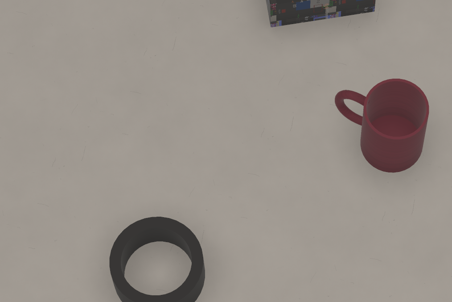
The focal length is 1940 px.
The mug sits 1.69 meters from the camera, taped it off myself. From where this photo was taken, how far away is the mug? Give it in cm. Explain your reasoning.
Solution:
Distance = 169.0 cm (your figure)
No estimate is needed, so the answer is 169.0 cm.
